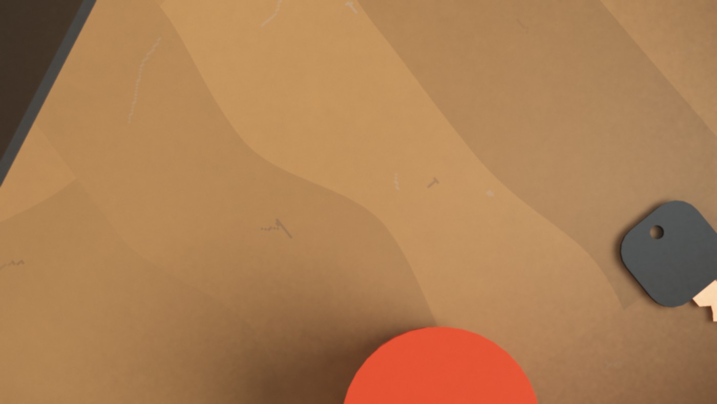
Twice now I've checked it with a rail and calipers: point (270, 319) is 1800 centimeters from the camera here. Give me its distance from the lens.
1800 centimeters can't be right. It looks like about 46.9 centimeters.
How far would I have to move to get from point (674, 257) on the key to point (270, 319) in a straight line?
roughly 11.8 centimeters
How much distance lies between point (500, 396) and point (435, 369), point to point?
roughly 1.7 centimeters
